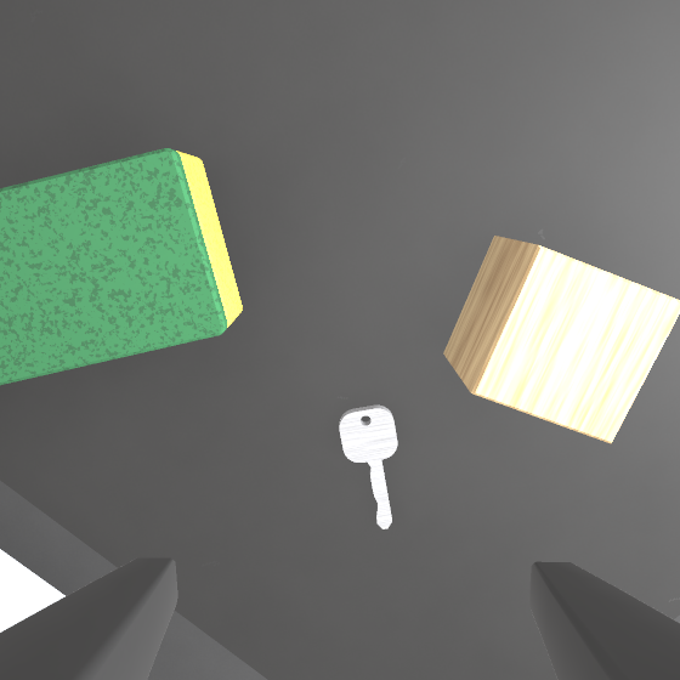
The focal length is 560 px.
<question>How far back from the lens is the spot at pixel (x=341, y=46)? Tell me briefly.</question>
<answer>The range from the camera to the spot at pixel (x=341, y=46) is 7.3 in.</answer>
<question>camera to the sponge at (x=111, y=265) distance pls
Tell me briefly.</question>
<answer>The sponge at (x=111, y=265) has a depth from the camera of 6.6 in.</answer>
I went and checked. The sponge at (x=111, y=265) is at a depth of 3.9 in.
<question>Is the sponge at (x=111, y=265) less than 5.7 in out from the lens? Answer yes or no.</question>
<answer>yes</answer>
